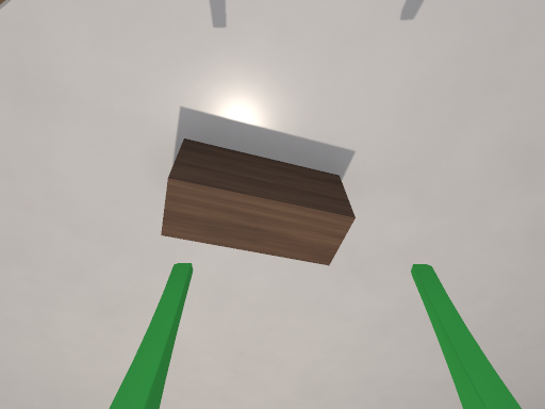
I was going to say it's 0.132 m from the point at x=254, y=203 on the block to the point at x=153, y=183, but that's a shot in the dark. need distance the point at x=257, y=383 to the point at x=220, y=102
roughly 0.414 m
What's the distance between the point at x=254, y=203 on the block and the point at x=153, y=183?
0.103 m or so.
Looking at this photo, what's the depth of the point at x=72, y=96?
Roughly 0.228 m.
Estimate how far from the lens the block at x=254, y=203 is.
Approximately 0.218 m.
